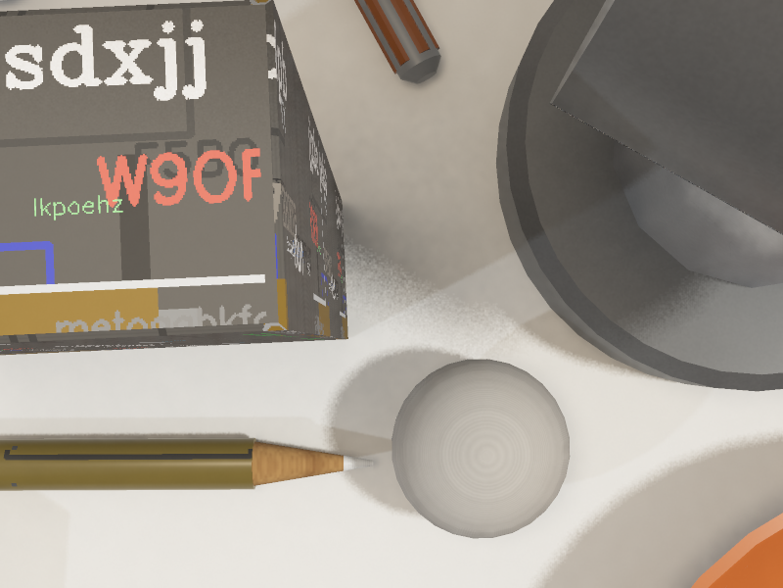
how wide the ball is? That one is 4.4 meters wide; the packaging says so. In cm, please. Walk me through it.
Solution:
4.4 meters can't be right, so I'll go by the picture.
Depth: about 27.4 cm
Edges: (391, 448), (569, 448)
Size in the image = 569 - 391 = 178 px
Focal length: about 1170 px
Physical size = depth * size in the image / focal length = 27.4 * 178 / 1170 = 4.2 cm
